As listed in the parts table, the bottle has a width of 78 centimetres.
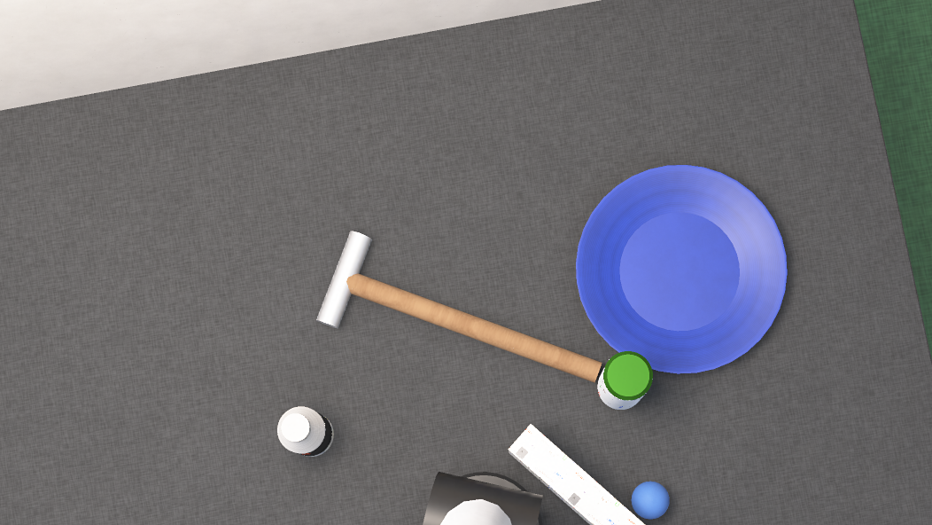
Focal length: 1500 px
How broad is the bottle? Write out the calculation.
78 centimetres can't be right, so I'll go by the picture.
Distance ~ 162.1 cm
Endpoints: (295, 452), (315, 411)
Span in the image = sqrt((315 - 295)**2 + (452 - 411)**2) = 46 px
Actual span = distance * span in the image / focal length = 162.1 * 46 / 1500 = 5.0 cm
